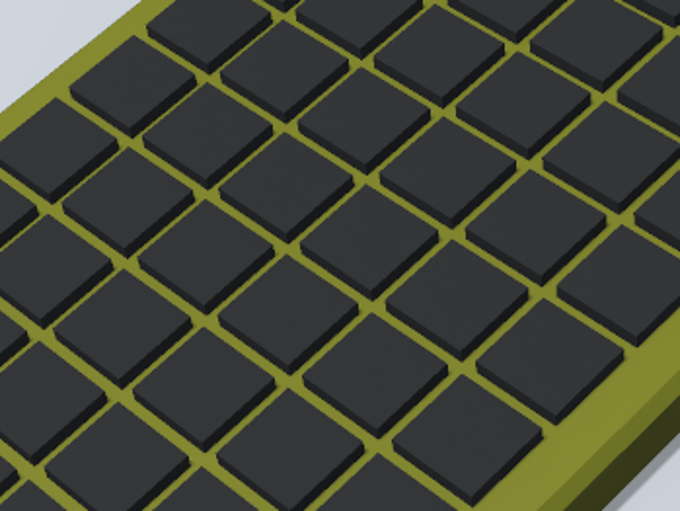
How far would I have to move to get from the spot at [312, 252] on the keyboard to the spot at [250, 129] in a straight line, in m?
0.03 m
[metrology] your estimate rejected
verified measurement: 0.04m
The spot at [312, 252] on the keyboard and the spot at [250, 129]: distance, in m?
0.04 m
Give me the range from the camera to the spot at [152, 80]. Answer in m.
That's 0.561 m.
